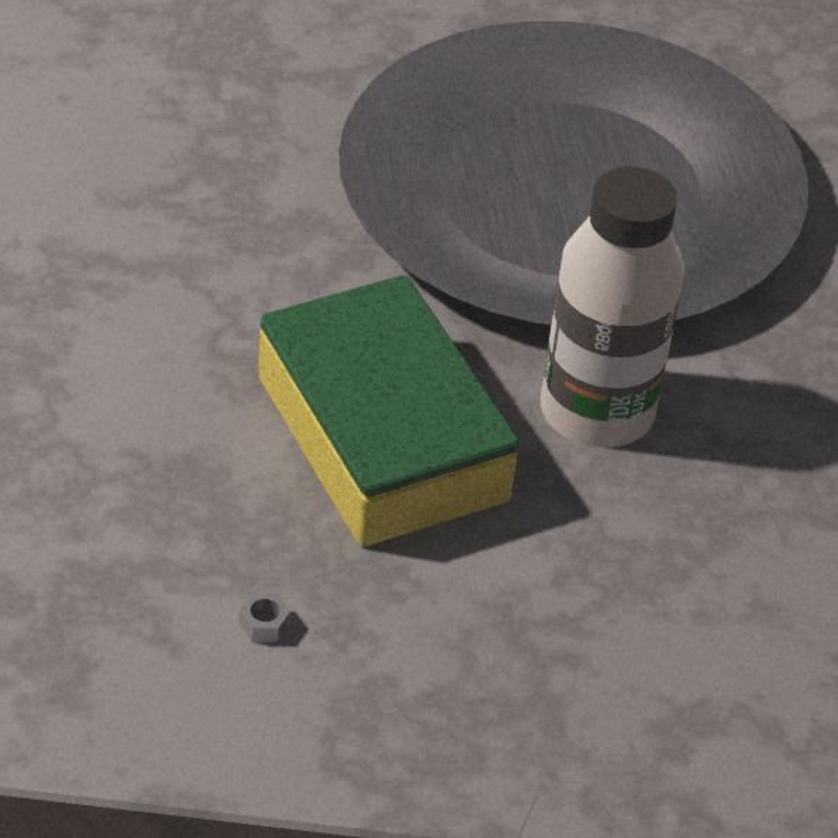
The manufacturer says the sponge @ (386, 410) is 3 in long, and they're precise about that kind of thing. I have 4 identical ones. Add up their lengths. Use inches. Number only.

12

